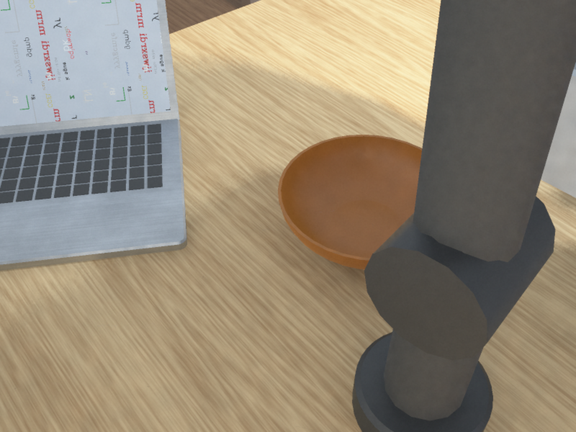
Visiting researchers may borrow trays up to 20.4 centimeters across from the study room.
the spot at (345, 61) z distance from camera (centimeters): 85.7
